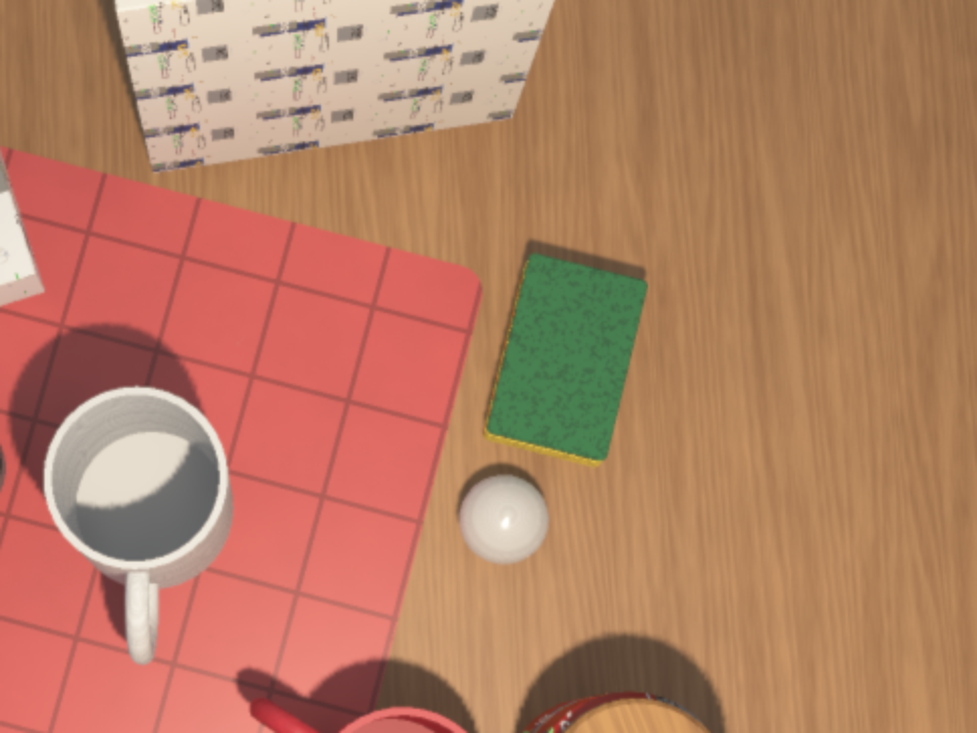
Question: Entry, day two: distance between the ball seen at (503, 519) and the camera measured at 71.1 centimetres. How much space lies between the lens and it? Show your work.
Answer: Distance from the camera ≈ 71.1 cm (from the question)
Answer: 71.1 cm
